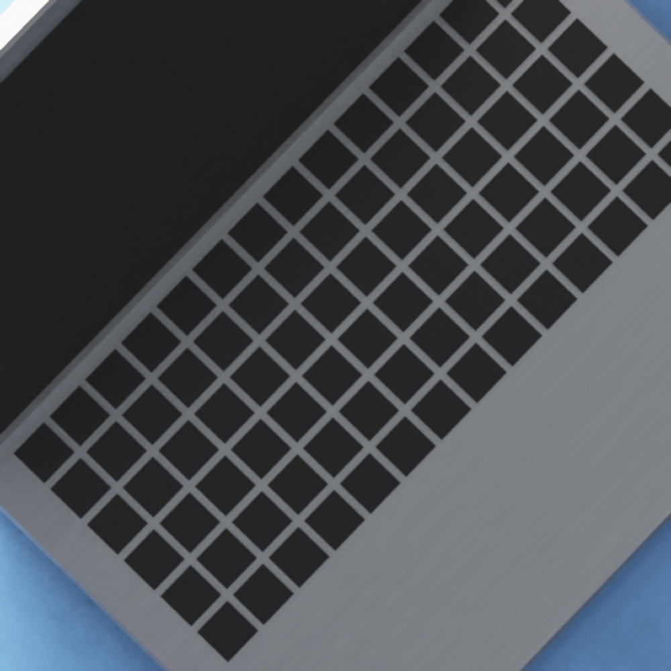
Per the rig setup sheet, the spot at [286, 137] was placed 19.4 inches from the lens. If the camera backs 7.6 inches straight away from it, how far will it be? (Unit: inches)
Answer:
27 inches
